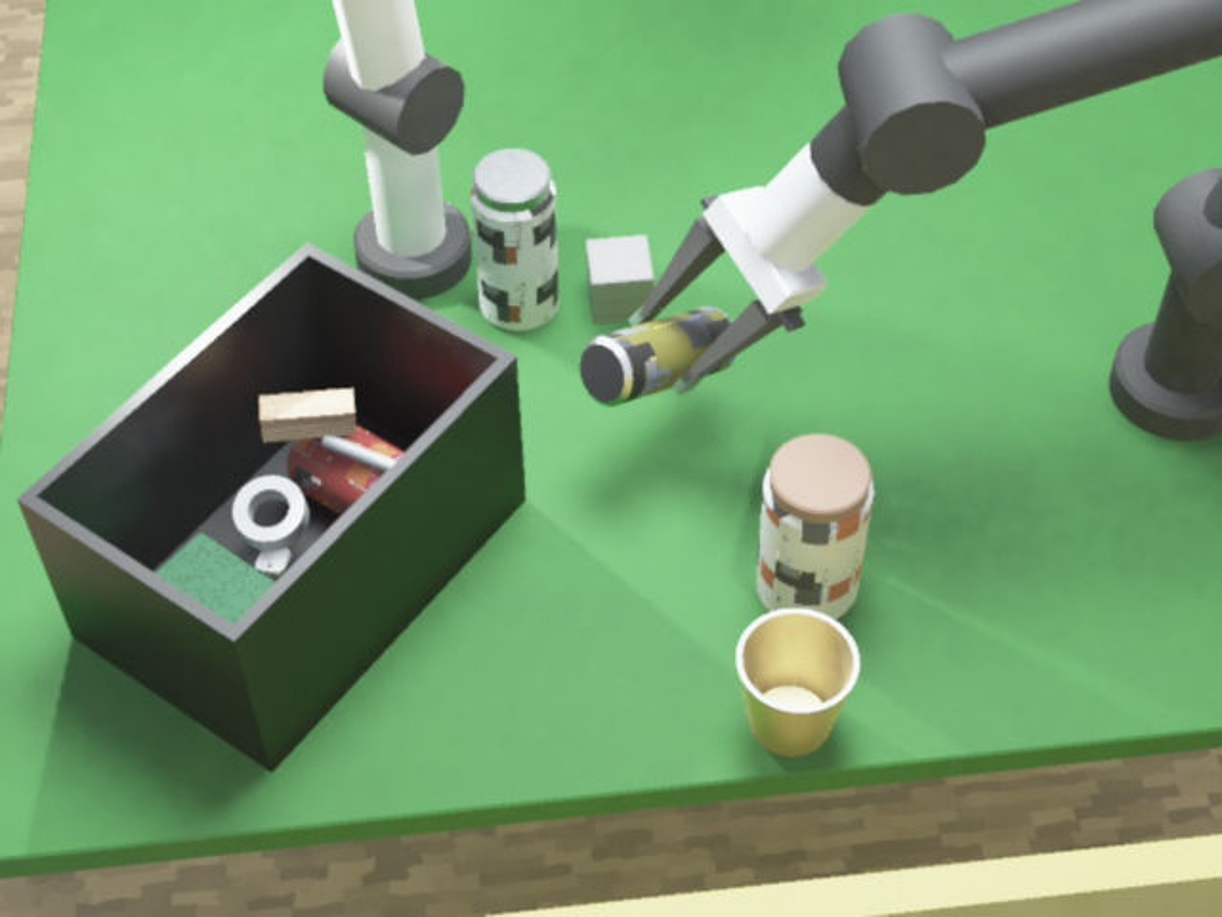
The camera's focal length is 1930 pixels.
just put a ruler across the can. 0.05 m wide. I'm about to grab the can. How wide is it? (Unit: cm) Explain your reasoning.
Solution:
Real span ~ 5.0 cm (from the question)
There's nothing to calculate: the width is 5.0 cm.
